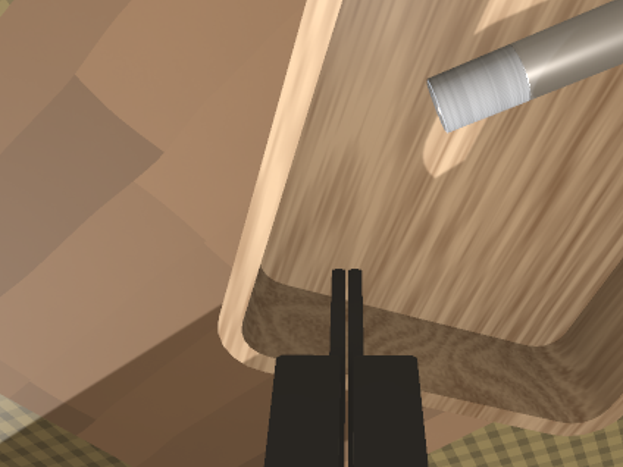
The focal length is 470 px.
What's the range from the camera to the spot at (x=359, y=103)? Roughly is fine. Estimated at 12 cm.
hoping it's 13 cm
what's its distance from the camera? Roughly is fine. About 12 cm from the camera.
